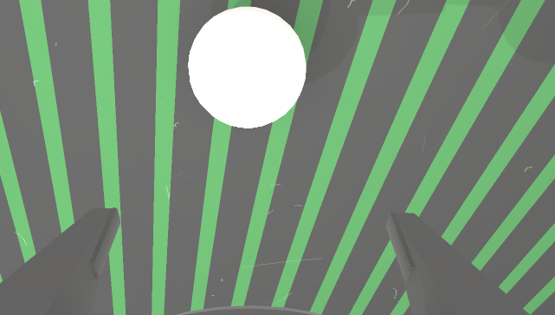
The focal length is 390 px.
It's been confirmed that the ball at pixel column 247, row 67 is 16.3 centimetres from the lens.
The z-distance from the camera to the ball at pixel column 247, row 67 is 16.3 centimetres.
